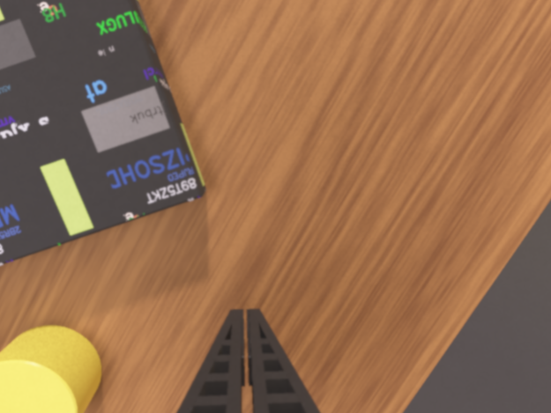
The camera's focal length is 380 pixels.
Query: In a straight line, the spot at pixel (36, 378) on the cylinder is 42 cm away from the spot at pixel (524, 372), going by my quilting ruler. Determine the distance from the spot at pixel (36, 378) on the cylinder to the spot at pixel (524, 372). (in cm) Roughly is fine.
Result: 42 cm
